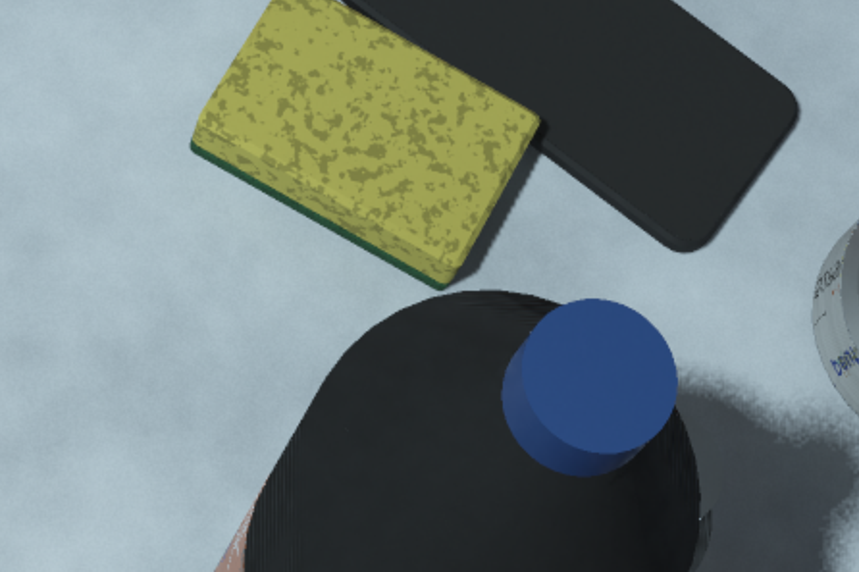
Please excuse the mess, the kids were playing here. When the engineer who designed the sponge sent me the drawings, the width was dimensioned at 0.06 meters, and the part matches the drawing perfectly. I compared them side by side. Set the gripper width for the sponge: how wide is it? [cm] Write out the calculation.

True span ≈ 6.0 cm (your figure)
No estimate is needed, so the answer is 6.0 cm.
